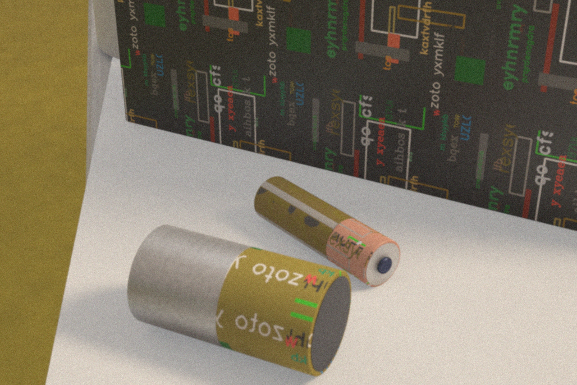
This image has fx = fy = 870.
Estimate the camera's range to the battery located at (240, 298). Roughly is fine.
Close to 0.2 meters.
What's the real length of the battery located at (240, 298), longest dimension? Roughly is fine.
I'd say 0.06 meters.
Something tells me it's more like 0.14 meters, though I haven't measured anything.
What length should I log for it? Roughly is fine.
0.06 meters end to end.
